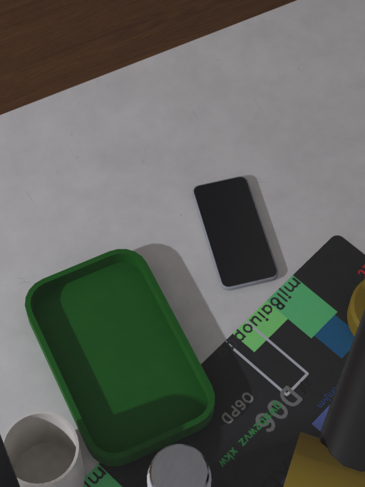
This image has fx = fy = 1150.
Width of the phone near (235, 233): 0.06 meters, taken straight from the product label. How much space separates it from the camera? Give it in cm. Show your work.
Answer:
Physical size = 6.0 cm (from the question)
Endpoints: (207, 241), (262, 224)
Size in pixels = √((262 − 207)² + (241 − 224)²) = 58 px
Depth = focal length × physical size ÷ size in pixels = 1150 × 6.0 ÷ 58 = 119.0 cm
